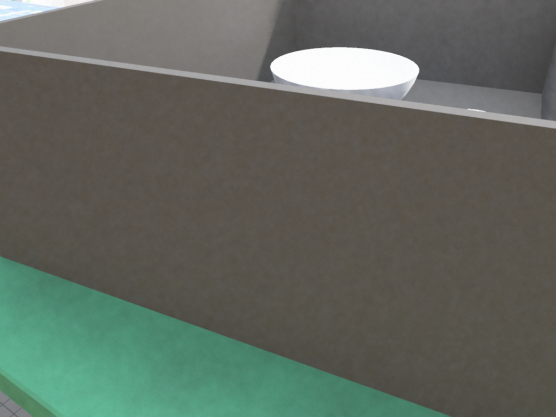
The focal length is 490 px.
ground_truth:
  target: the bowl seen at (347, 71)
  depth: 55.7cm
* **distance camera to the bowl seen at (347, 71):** 55.7cm.
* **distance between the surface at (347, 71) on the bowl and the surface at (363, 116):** 41.6cm.
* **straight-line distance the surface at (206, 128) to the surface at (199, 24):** 29.2cm.
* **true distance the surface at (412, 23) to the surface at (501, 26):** 9.8cm.
